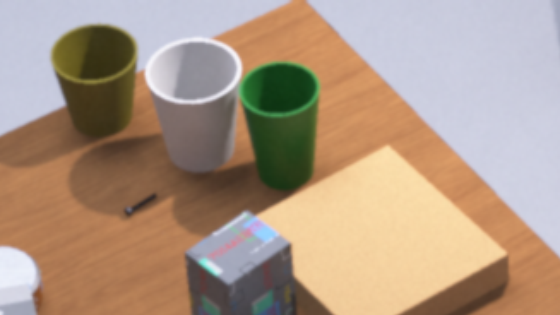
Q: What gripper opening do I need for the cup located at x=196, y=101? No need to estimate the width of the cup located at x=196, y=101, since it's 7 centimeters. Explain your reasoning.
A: True span ~ 7.0 cm (from the question)
No estimate is needed, so the answer is 7.0 cm.
